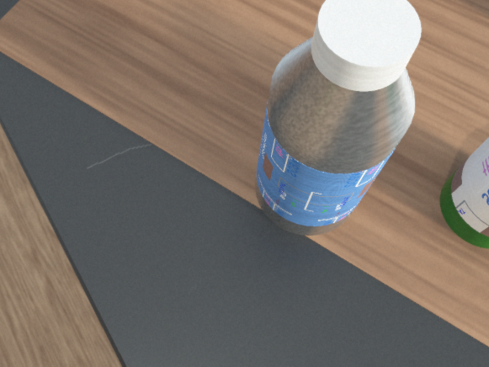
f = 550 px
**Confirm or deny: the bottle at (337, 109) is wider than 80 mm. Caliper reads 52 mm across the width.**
No.

